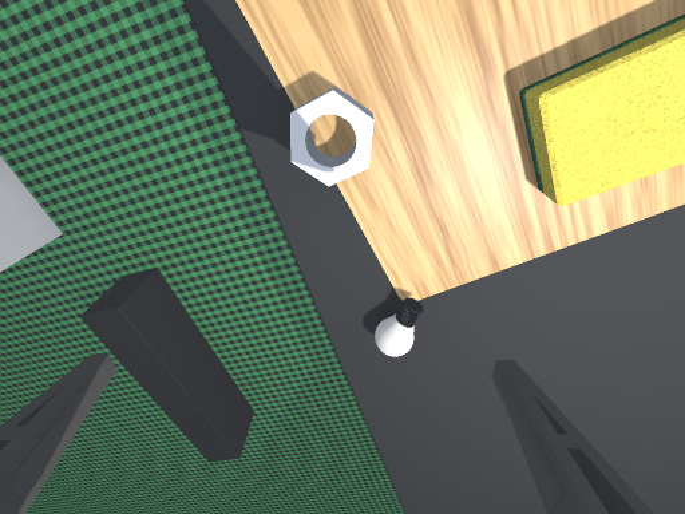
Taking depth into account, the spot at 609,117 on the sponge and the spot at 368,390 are 23.9 cm apart.
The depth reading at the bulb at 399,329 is 22.1 cm.
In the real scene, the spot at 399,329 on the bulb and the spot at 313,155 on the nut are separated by 12.1 cm, point to point.
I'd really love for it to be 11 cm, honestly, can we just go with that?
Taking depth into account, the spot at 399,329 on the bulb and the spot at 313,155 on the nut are 12.1 cm apart.
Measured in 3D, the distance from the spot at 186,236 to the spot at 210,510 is 205.3 cm.
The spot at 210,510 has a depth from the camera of 224.1 cm.
